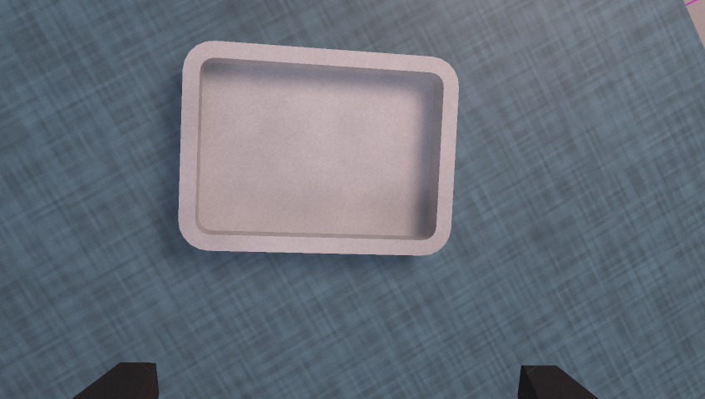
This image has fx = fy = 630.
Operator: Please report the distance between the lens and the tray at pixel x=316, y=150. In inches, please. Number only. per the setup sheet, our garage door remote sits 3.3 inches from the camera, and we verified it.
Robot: 9.4
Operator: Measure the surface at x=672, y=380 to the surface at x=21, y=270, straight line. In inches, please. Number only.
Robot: 10.4
